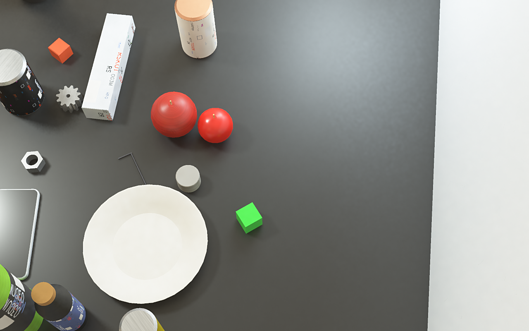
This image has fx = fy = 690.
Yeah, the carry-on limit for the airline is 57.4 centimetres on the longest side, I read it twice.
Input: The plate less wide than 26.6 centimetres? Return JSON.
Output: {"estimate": true}
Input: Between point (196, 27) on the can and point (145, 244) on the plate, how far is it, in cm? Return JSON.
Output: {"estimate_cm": 38.3}
